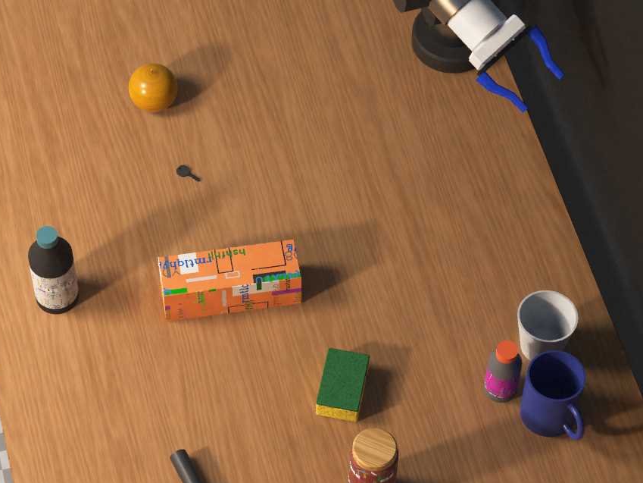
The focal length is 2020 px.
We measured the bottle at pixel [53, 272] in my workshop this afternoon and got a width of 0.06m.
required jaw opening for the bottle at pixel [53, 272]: 0.06m
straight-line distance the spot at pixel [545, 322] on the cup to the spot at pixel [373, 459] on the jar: 0.39m
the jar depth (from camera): 2.58m
